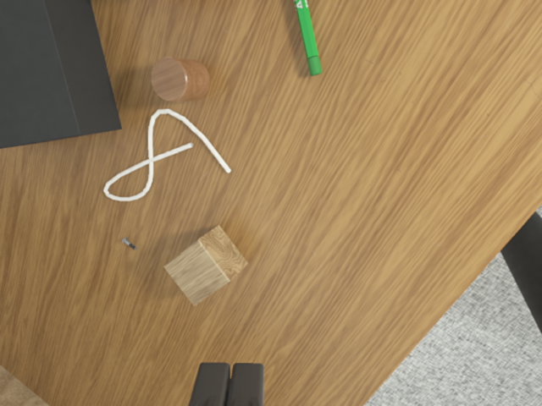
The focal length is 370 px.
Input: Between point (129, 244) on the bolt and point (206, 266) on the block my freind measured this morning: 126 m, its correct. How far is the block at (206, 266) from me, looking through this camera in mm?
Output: 339 mm
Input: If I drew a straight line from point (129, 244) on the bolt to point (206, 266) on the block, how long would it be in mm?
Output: 126 m can't be right. It looks like about 126 mm.
